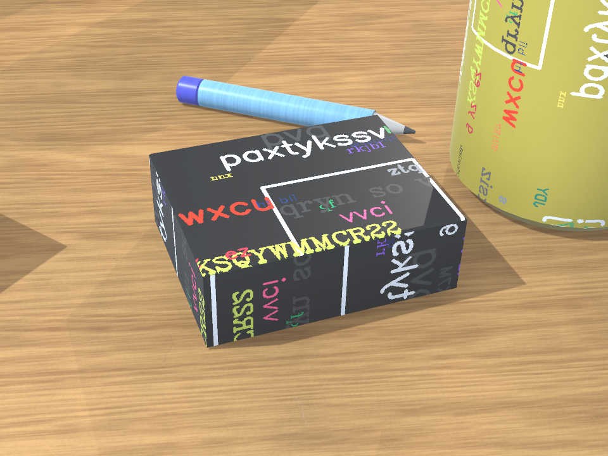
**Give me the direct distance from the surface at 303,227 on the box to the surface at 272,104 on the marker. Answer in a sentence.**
The segment joining the surface at 303,227 on the box and the surface at 272,104 on the marker has a length of 11.4 centimeters.

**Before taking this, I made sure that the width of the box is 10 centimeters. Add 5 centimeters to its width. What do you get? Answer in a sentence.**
It works out to 15 centimeters.

